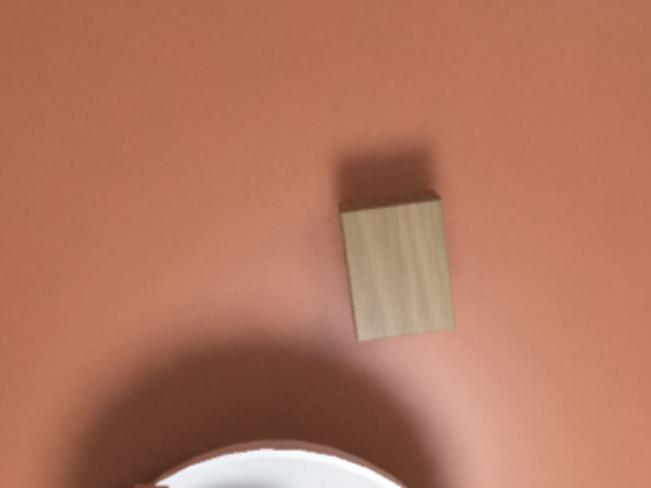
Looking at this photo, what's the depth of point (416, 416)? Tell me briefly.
Seen from the camera, point (416, 416) lies at a depth of 16.8 inches.
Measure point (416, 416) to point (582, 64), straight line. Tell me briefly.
The distance from point (416, 416) to point (582, 64) is 7.3 inches.
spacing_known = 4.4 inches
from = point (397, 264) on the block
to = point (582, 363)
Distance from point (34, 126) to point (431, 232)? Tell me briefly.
From point (431, 232) to point (34, 126) it is 7.2 inches.
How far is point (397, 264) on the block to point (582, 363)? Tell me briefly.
The 3D distance between point (397, 264) on the block and point (582, 363) comes to 4.4 inches.
